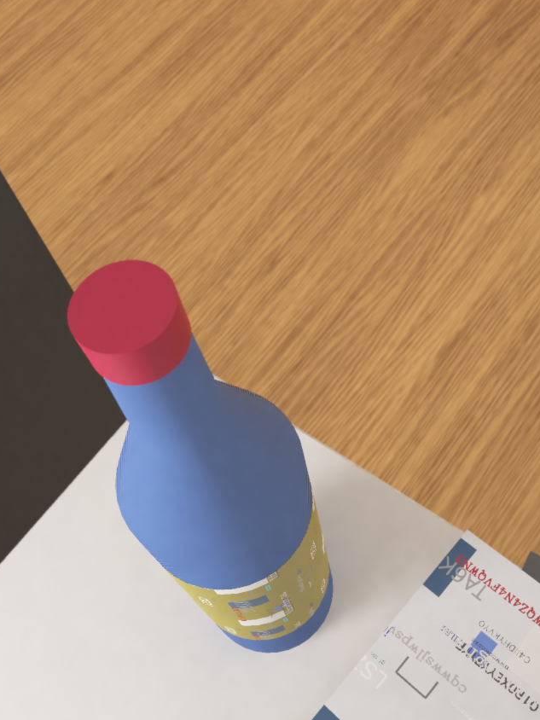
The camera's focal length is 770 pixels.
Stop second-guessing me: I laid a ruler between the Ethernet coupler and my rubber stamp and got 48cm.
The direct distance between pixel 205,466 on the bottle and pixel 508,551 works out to 114cm.
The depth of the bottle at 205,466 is 25cm.
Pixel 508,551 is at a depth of 128cm.
